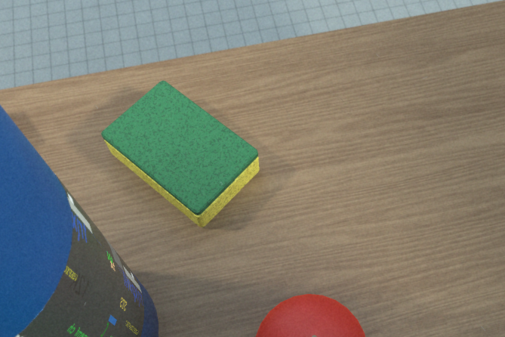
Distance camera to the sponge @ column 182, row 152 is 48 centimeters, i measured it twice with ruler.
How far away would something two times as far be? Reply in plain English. That would be 96 centimeters.
